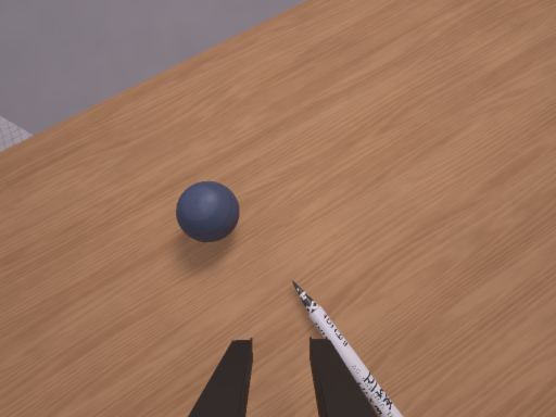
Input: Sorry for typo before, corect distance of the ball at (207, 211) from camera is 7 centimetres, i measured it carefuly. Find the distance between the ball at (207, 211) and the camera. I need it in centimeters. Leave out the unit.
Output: 7
